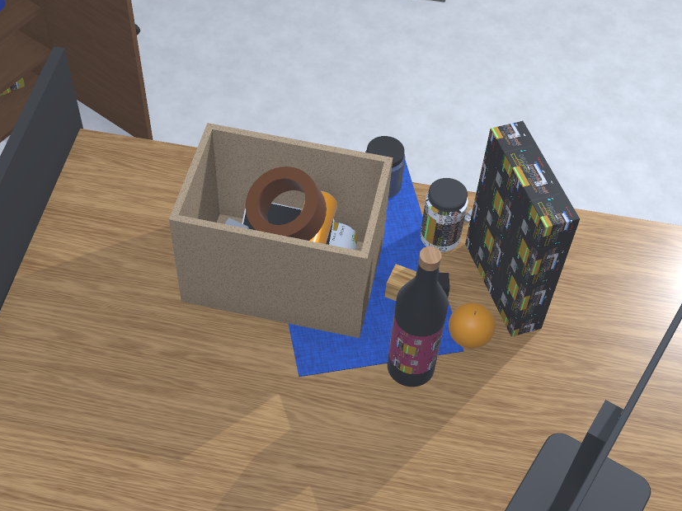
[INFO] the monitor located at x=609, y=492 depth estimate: 1.59 m
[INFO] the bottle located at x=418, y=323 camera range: 1.55 m
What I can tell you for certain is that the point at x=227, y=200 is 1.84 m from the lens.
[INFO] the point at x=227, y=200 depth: 1.84 m
